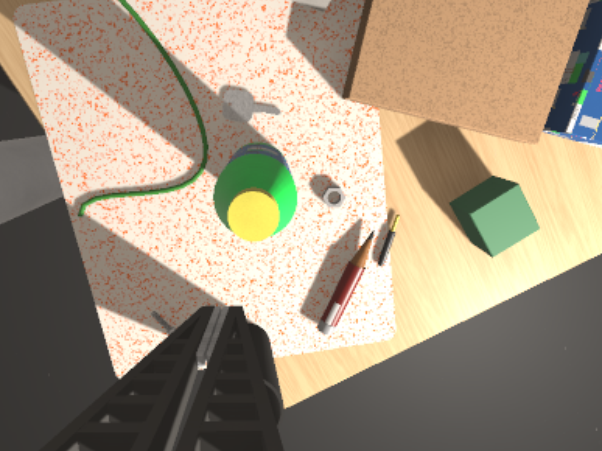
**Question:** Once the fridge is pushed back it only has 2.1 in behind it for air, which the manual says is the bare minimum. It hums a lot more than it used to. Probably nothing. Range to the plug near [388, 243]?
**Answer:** Roughly 18.3 in.

